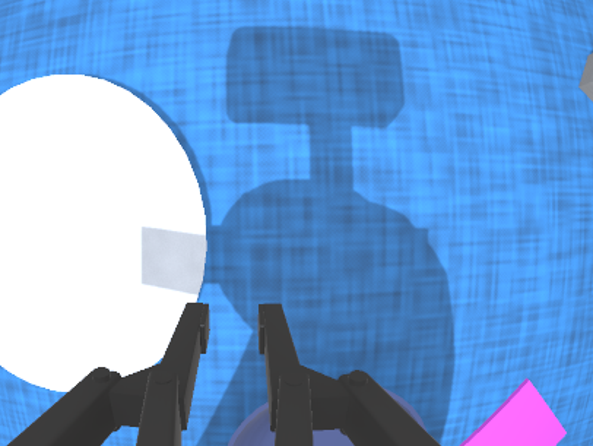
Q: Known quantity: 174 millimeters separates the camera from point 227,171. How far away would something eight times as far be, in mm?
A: 1392 millimeters
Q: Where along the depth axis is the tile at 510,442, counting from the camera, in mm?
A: 188 millimeters
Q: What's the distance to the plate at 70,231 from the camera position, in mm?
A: 167 millimeters
